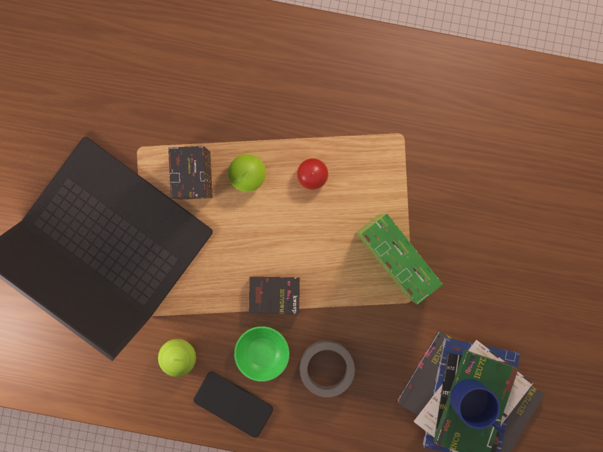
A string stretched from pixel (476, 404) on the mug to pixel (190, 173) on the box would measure 68 centimeters.
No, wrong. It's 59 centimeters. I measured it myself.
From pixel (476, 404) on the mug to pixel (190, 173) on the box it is 59 centimeters.
